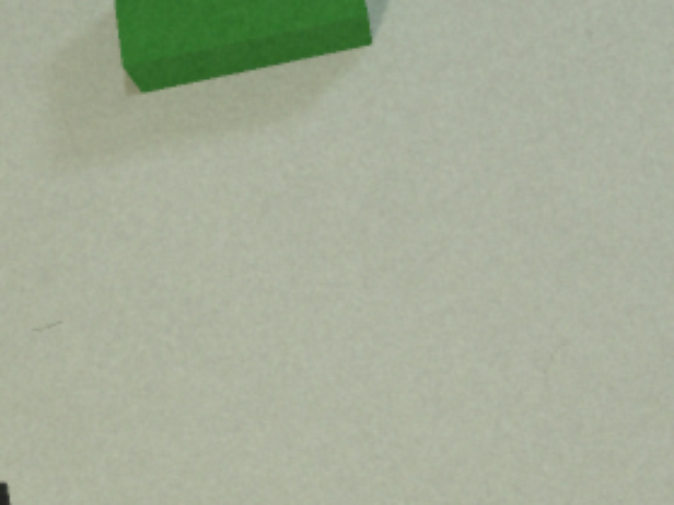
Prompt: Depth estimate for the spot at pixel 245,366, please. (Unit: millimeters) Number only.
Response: 245

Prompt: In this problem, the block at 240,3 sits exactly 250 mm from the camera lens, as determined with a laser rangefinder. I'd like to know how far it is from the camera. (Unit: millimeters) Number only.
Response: 250

